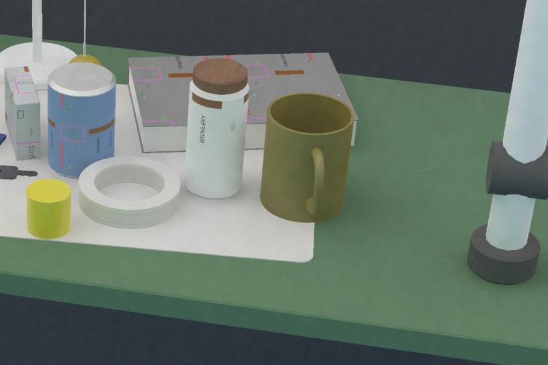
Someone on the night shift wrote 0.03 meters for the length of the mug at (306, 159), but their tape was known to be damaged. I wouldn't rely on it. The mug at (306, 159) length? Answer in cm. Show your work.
Depth ≈ 165.4 cm
Opposite edges: (301, 222), (312, 93)
Size in pixels = √((312 − 301)² + (222 − 93)²) = 129 px
Focal length ≈ 1560 px
Actual size = depth × size in pixels / focal length = 165.4 × 129 / 1560 = 13.7 cm
